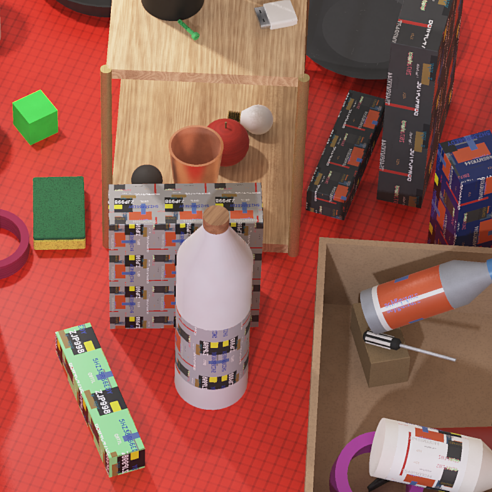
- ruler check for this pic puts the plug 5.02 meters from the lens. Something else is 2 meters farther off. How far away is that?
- 7.02 meters
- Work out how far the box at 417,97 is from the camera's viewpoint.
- 5.14 meters
